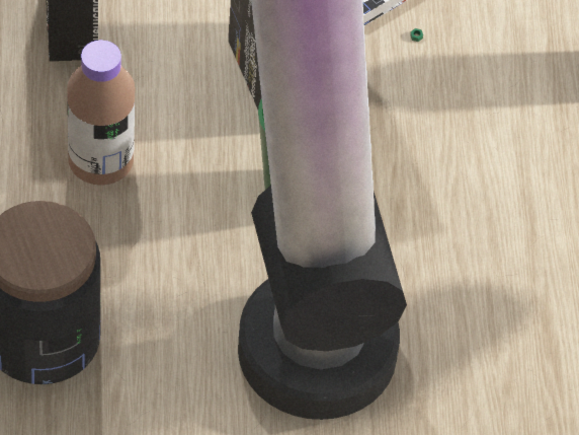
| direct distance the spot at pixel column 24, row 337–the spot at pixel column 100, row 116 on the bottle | 0.2 metres |
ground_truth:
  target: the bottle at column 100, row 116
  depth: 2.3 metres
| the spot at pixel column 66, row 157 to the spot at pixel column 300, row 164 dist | 0.41 metres |
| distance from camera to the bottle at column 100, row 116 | 2.3 metres |
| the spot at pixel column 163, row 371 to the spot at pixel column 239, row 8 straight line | 0.32 metres |
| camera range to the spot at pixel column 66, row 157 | 2.39 metres |
